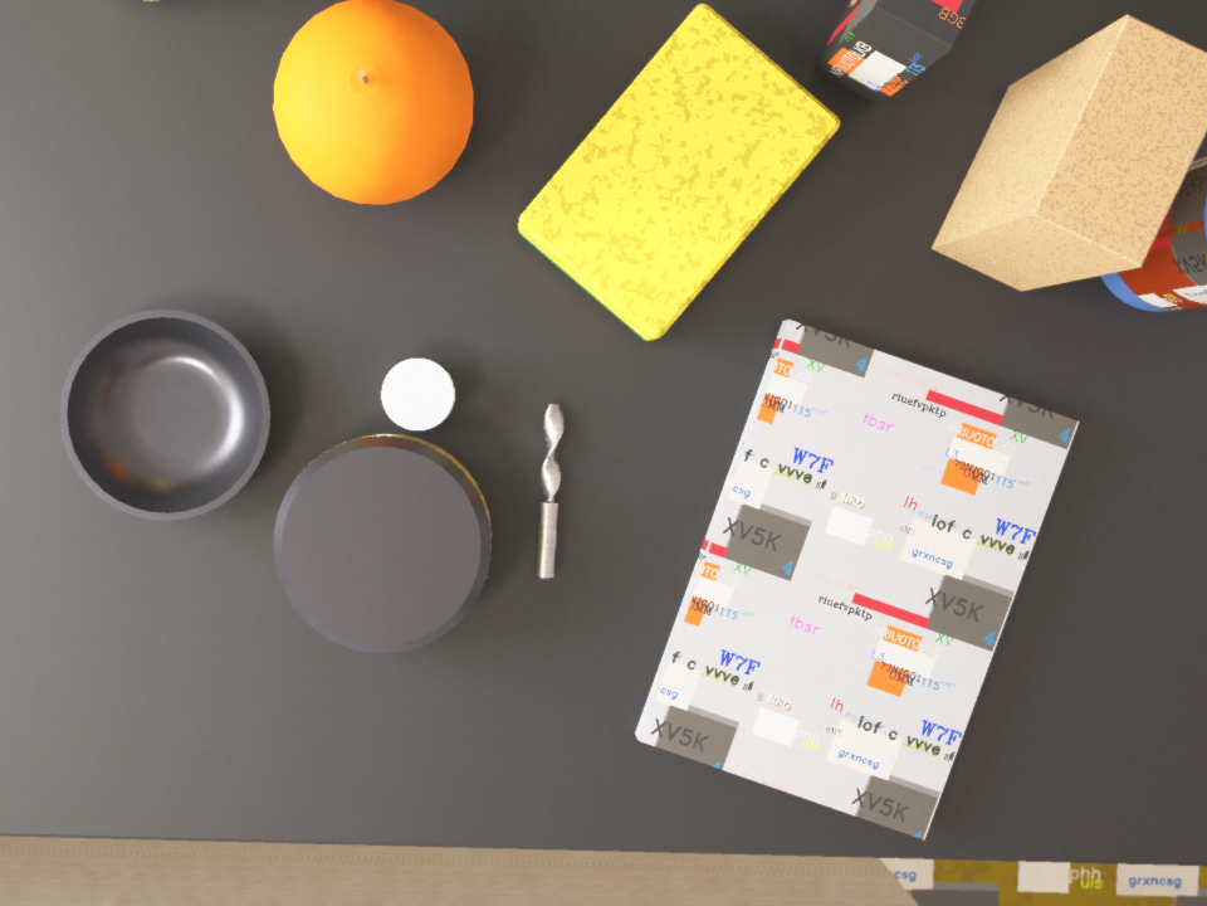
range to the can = 19.5 inches
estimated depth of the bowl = 20.6 inches
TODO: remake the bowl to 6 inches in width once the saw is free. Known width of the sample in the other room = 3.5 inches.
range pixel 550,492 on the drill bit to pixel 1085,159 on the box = 9 inches
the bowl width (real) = 3.2 inches
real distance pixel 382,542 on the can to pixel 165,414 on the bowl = 4.3 inches
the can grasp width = 3.3 inches
